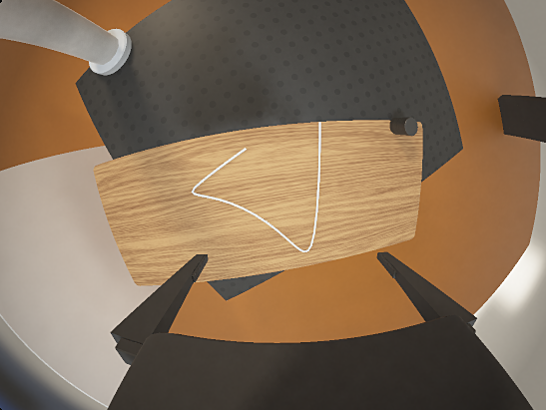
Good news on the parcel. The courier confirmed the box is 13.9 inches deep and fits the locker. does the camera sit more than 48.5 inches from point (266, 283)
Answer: Yes
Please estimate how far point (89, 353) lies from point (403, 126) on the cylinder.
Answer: 30.5 inches
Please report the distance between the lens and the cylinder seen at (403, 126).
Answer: 12.2 inches
